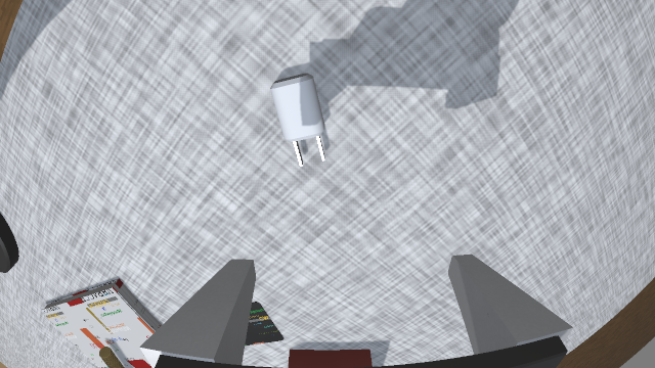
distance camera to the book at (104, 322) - 243mm
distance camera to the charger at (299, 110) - 156mm
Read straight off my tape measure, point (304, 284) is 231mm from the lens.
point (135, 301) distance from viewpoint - 239mm
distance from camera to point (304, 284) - 231mm
